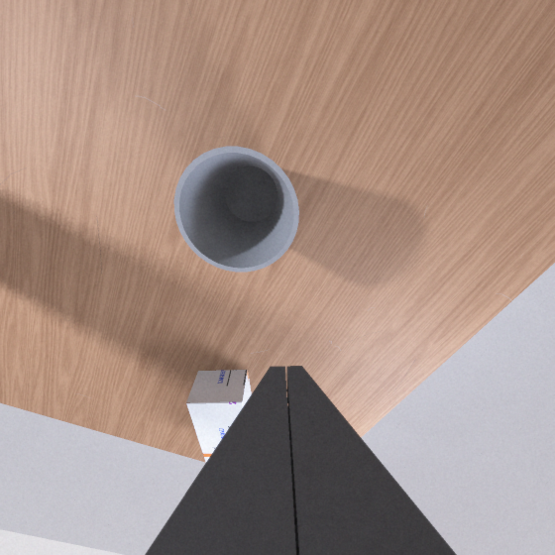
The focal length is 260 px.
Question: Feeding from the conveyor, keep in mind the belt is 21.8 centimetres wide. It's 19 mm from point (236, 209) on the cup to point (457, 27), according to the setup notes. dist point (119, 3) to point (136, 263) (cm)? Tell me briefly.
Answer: Close to 18.7 centimetres.

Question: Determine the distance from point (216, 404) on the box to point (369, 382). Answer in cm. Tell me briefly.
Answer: Approximately 18.4 centimetres.

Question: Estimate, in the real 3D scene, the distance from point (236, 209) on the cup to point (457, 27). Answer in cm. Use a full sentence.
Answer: It looks closer to 19.3 centimetres, so I'd double-check that 19 mm.

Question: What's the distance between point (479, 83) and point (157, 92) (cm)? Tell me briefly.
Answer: Approximately 23 centimetres.

